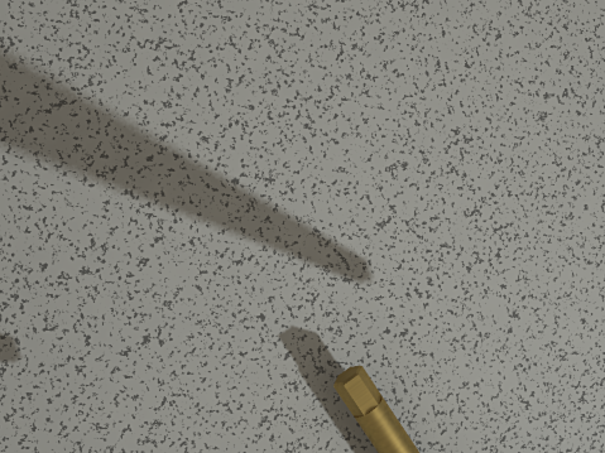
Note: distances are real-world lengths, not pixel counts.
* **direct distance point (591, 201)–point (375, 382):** 0.084m
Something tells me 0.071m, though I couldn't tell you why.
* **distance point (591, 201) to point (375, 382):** 0.084m
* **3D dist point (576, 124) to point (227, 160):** 0.103m
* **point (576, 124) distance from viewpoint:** 0.157m
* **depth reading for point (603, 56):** 0.159m
